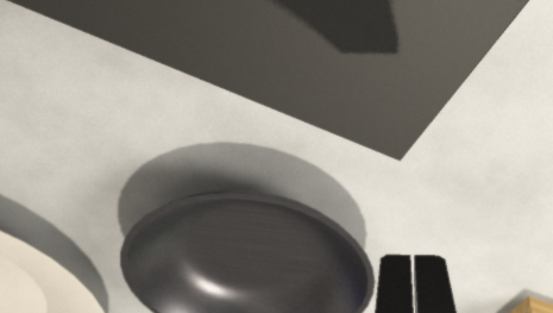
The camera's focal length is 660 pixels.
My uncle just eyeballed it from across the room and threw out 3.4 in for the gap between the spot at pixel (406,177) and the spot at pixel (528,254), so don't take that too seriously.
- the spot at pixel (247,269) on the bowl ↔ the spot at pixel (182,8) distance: 6.9 in.
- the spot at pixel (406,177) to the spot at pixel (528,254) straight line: 3 in.
